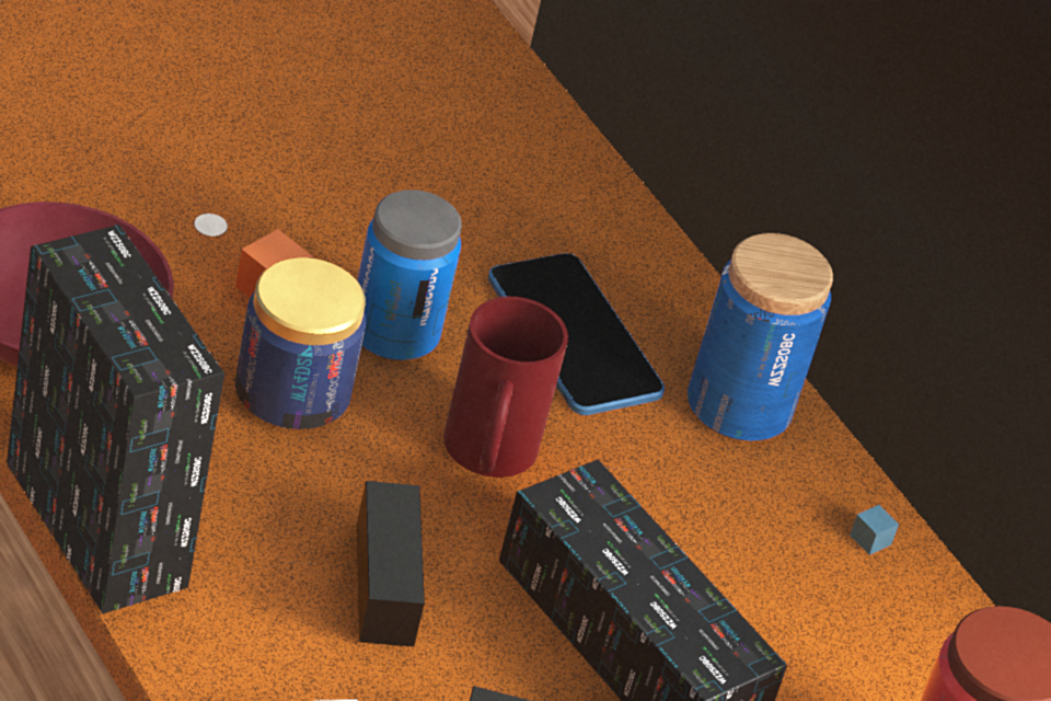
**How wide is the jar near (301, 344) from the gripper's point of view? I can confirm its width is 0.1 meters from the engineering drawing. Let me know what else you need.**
0.1 meters

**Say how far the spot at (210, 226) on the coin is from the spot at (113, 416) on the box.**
~0.51 meters

